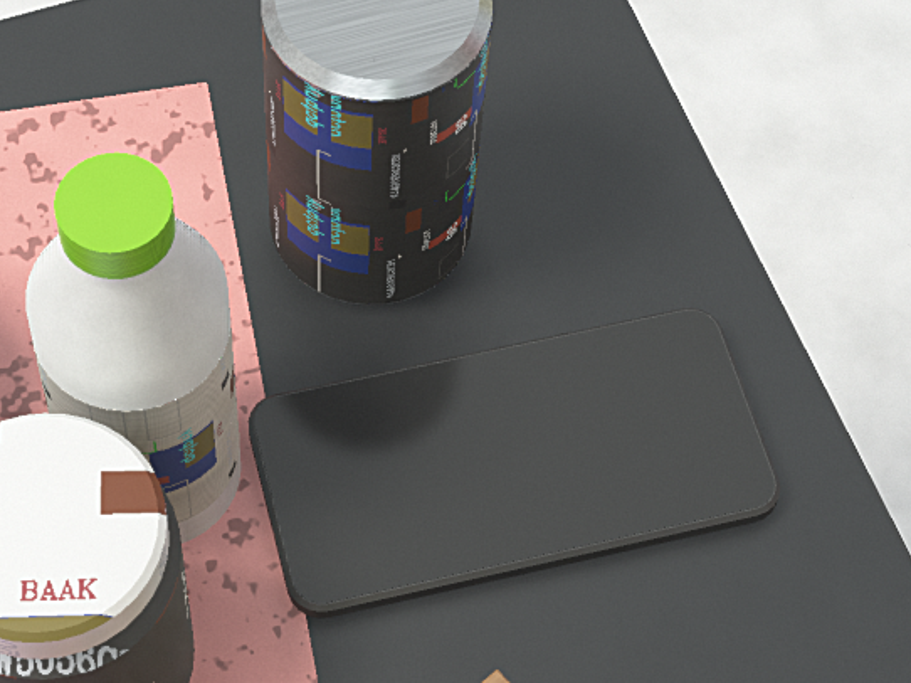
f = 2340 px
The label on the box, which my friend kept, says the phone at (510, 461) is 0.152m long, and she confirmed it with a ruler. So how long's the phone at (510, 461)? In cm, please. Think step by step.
Real span = 15.2 cm (as stated)
Answer: 15.2 cm
